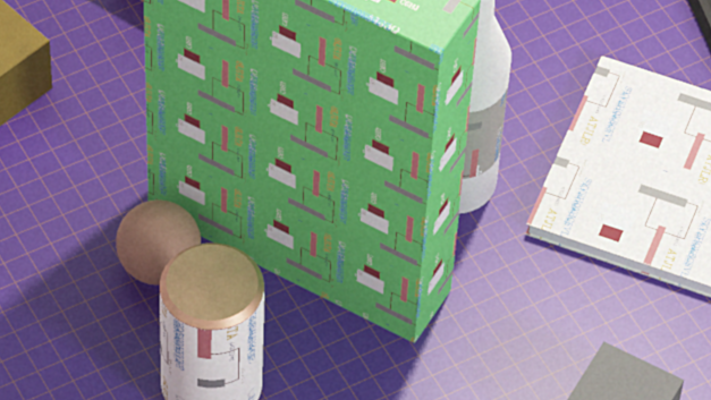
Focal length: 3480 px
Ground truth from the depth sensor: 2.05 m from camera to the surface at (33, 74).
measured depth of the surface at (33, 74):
2.05 m
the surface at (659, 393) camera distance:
1.91 m
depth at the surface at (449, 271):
1.98 m
